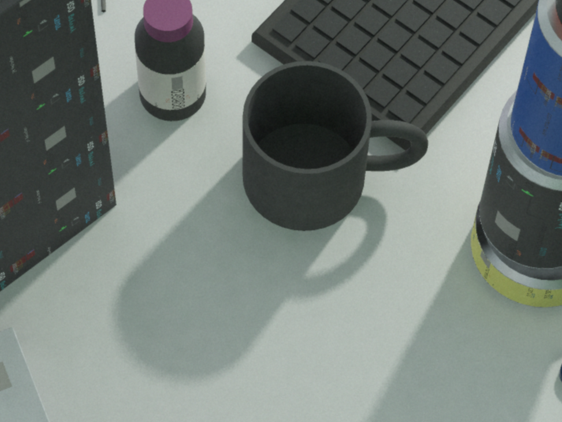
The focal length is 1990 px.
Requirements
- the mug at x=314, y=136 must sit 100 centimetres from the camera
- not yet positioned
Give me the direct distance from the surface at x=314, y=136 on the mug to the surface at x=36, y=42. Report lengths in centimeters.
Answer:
About 28.4 cm, straight-line.
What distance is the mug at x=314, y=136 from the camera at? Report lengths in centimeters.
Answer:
About 126.8 cm.
